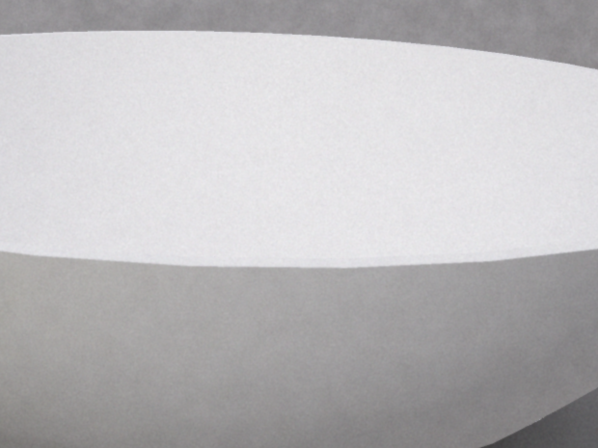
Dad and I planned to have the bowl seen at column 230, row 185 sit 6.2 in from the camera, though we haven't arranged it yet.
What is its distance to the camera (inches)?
11.2 in
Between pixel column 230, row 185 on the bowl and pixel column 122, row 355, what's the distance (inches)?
6.1 in
